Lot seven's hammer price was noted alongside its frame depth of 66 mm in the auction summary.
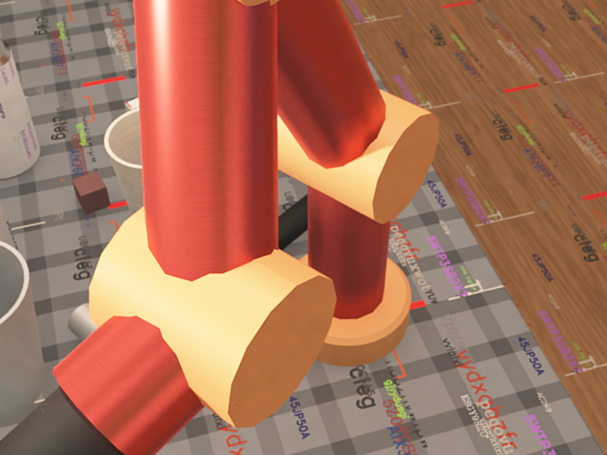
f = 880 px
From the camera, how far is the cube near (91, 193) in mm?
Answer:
About 774 mm
